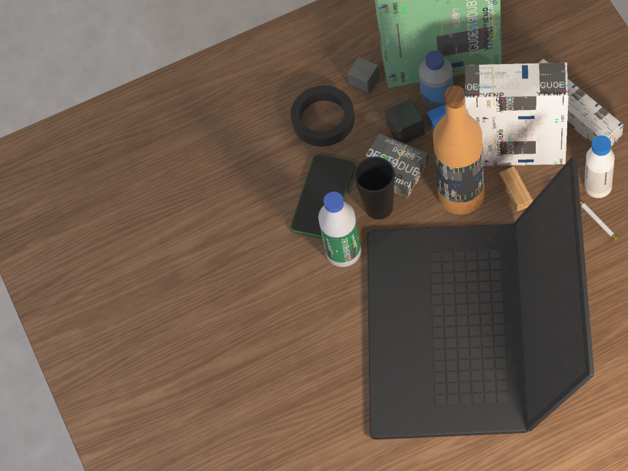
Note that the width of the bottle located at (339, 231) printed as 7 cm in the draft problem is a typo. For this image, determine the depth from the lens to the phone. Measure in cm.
~283 cm
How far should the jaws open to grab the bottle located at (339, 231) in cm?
~5 cm
